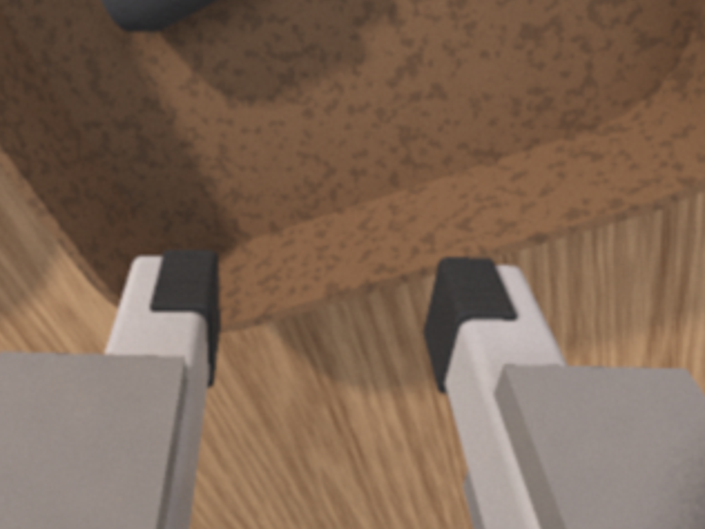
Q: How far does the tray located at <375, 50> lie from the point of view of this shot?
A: 0.163 meters.
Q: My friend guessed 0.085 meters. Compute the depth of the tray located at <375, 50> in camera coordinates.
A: 0.163 meters.
